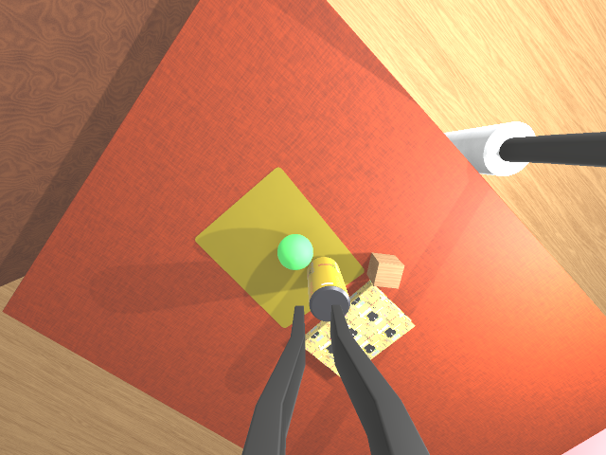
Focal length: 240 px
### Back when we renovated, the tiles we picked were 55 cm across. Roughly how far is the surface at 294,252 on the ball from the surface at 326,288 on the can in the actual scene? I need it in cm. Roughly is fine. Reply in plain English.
Roughly 8 cm in a straight line.

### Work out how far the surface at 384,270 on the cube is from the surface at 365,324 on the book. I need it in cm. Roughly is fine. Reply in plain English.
I'd say 15 cm.

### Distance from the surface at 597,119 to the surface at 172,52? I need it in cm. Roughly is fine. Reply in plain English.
approx 179 cm

